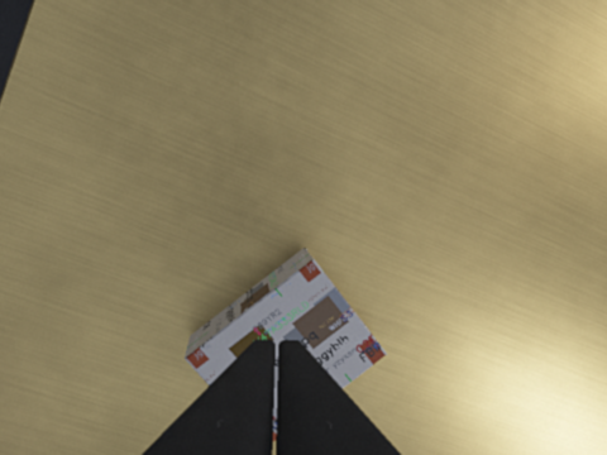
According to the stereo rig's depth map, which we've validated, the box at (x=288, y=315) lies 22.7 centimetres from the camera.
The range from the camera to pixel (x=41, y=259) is 23.2 centimetres.
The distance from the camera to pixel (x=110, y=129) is 22.7 centimetres.
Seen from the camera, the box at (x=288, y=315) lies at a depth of 22.7 centimetres.
